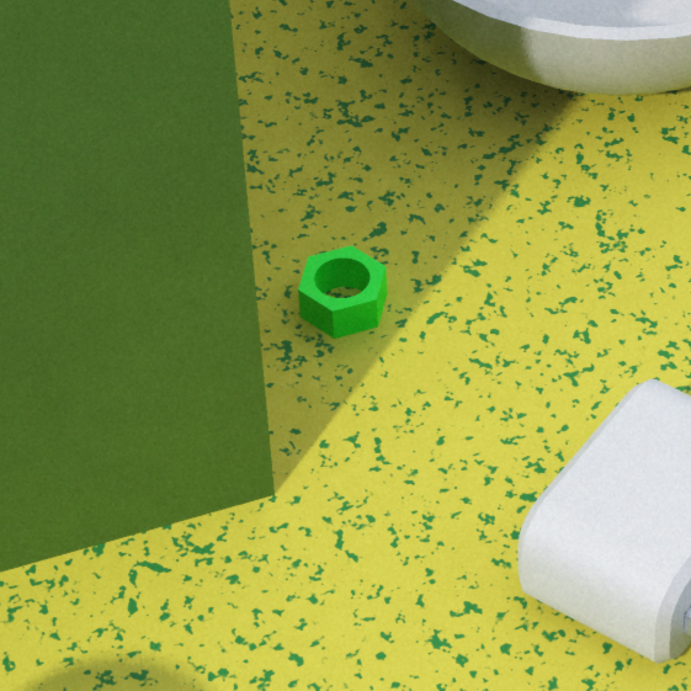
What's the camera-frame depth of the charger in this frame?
0.416 meters
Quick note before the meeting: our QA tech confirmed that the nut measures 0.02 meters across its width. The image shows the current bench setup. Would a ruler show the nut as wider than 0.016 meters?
yes
